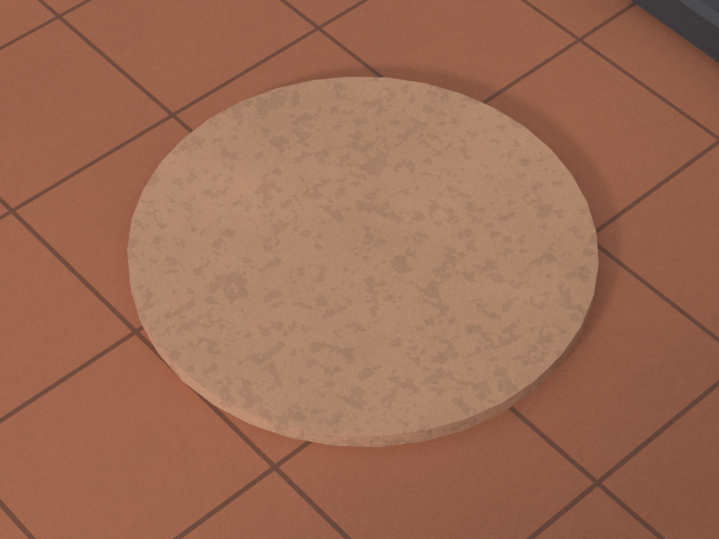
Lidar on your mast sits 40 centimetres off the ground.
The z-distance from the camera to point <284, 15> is 43.9 centimetres.
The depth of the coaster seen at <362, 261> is 38.3 centimetres.
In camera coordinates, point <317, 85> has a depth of 41.8 centimetres.
